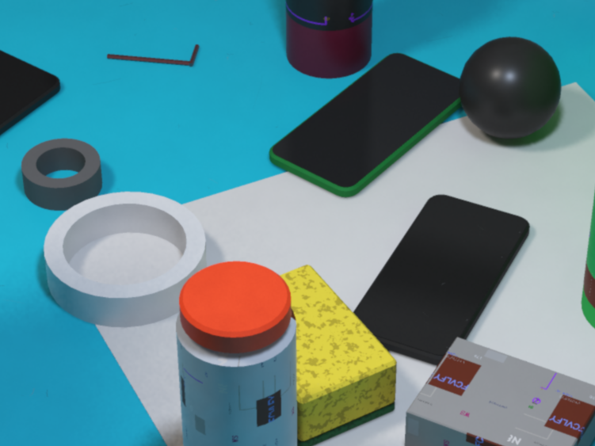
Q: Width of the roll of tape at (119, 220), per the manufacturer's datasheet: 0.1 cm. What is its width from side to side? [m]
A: That 0.1 cm doesn't fit this picture. I'd estimate 0.1 m.
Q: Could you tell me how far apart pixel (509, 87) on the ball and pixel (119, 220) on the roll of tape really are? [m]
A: 0.3 m.
